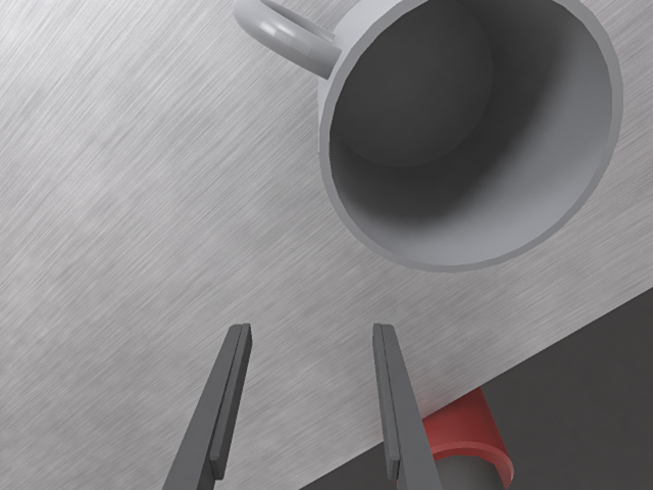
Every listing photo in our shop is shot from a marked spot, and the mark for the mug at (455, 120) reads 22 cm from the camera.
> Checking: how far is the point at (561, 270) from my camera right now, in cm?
26.9
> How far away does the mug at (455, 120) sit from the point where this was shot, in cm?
22
